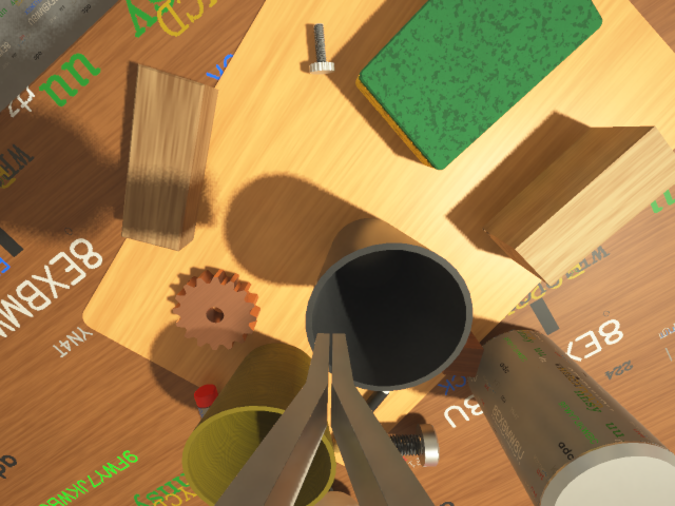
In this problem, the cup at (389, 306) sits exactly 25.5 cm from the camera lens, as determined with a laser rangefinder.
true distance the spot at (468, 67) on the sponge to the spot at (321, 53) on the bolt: 9.1 cm.
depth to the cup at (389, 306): 25.5 cm.
